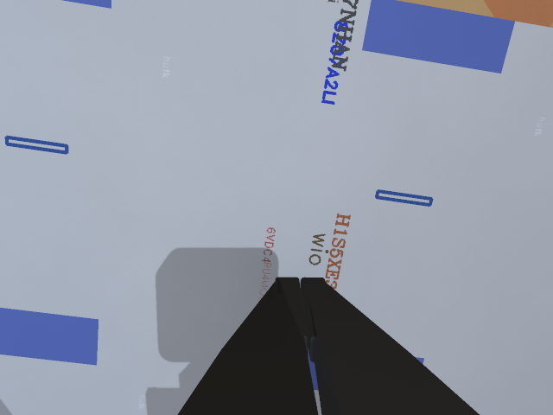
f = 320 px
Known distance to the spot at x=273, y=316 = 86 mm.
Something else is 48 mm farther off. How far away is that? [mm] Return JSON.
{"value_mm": 134}

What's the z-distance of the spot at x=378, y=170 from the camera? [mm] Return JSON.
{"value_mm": 109}

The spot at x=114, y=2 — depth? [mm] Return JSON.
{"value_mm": 97}

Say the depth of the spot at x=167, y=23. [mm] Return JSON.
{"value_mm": 98}

